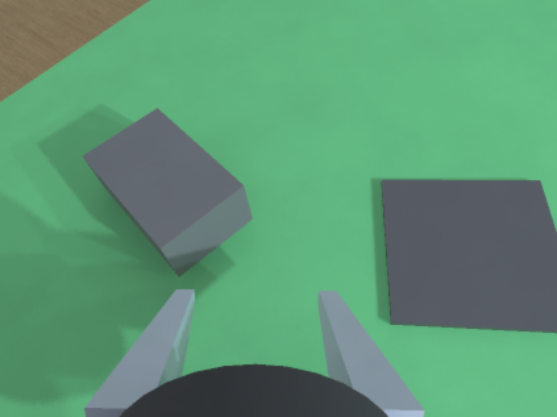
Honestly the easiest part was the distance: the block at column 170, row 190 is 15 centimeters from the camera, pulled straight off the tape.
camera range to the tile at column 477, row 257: 15 centimeters
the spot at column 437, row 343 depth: 14 centimeters
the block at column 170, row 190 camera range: 15 centimeters
